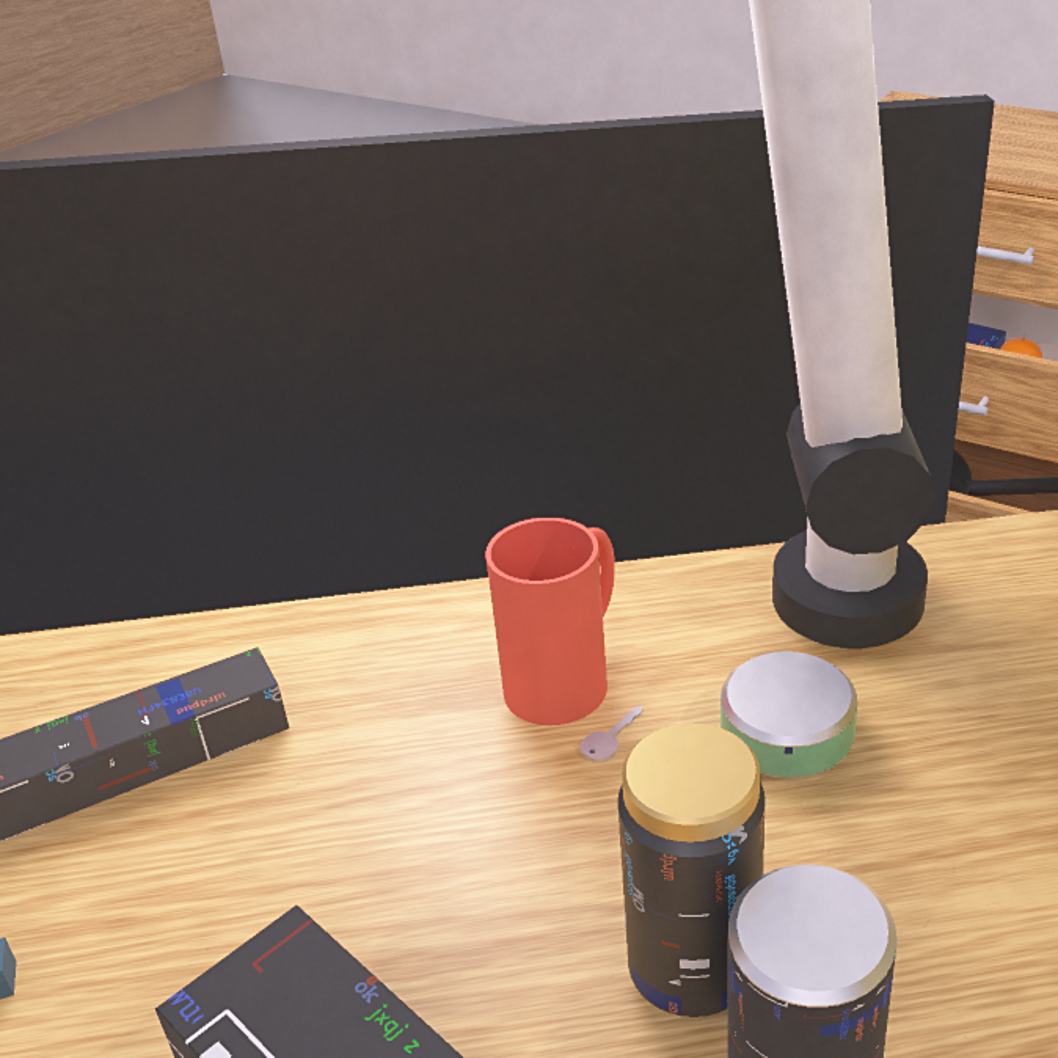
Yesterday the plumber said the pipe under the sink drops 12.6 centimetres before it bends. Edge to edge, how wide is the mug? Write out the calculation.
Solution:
Depth ≈ 79.2 cm
Edges: (495, 628), (604, 614)
Size in pixels = √((604 - 495)² + (628 - 614)²) = 110 px
Focal length ≈ 1280 px
Actual size = depth × size in pixels / focal length = 79.2 × 110 / 1280 = 6.8 cm
